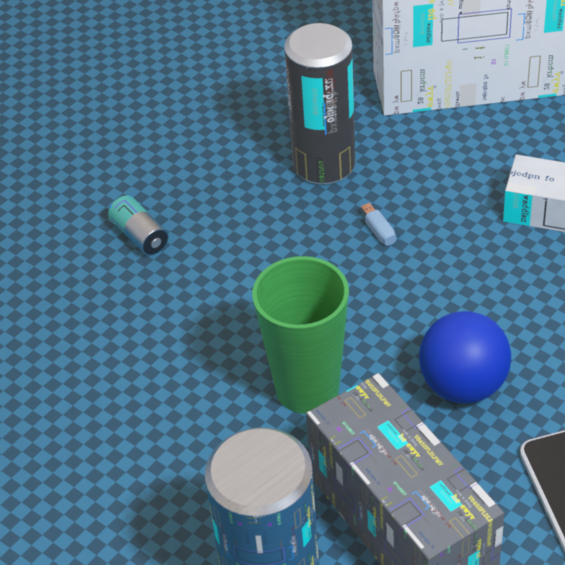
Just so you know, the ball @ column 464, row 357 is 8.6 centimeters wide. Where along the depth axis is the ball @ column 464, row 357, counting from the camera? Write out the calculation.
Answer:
Physical size ≈ 8.6 cm (your figure)
Edges: (419, 353), (510, 361)
Apparent size = √((510 − 419)² + (361 − 353)²) = 91 px
Focal length ≈ 1510 px
Depth = focal length × physical size / apparent size = 1510 × 8.6 / 91 = 142.7 cm
